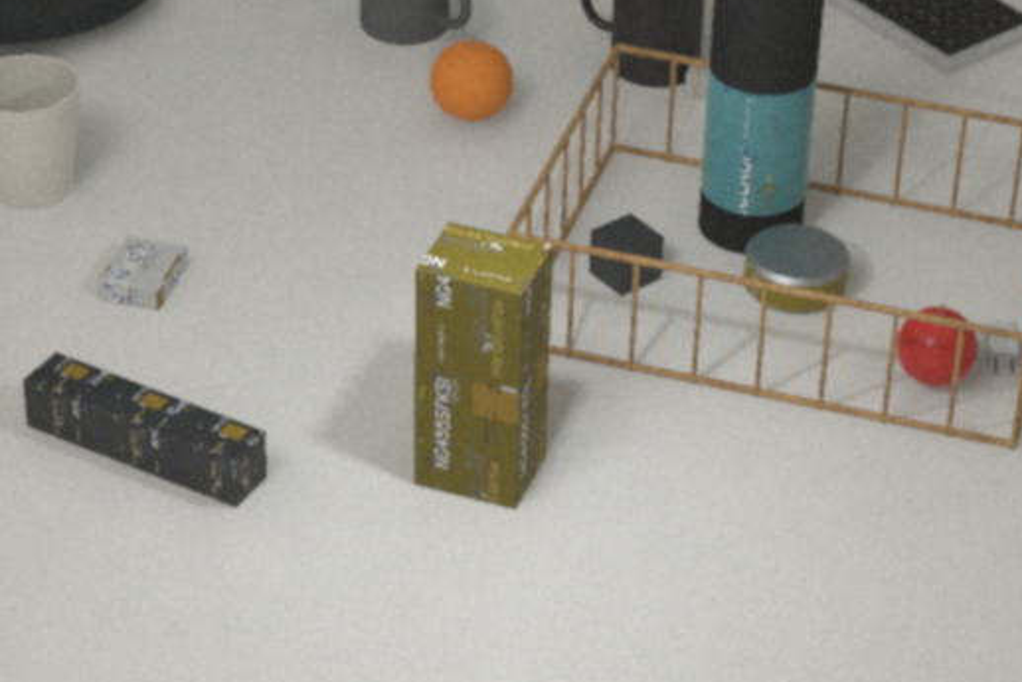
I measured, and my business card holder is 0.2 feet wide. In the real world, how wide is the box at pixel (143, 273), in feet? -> 0.2 feet
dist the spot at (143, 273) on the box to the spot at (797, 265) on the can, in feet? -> 1.7 feet
